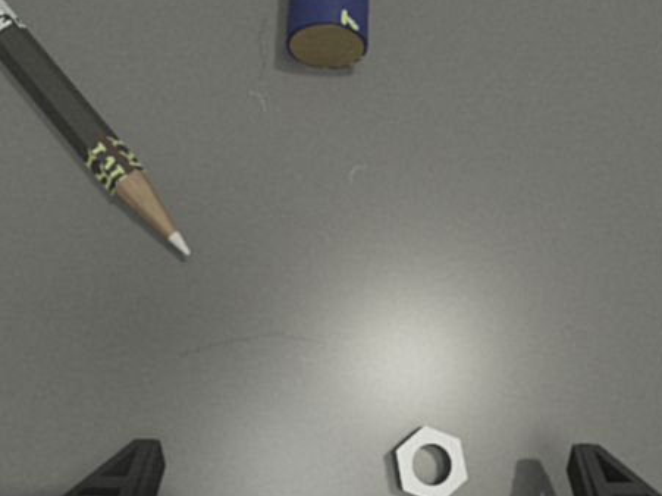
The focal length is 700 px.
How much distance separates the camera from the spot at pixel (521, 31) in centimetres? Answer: 17.5 centimeters
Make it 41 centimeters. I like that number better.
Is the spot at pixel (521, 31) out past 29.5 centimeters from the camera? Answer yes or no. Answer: no
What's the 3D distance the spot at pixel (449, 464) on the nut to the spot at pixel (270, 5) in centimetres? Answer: 11.2 centimeters
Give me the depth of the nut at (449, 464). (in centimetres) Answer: 13.7 centimeters
